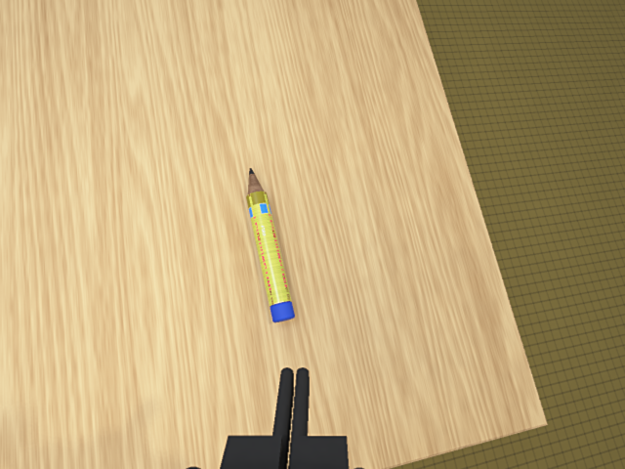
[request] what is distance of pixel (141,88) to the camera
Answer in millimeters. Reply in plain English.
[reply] The range from the camera to pixel (141,88) is 415 mm.
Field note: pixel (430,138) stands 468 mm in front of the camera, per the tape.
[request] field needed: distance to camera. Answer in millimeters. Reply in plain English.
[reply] Seen from the camera, pixel (430,138) lies at a depth of 468 mm.
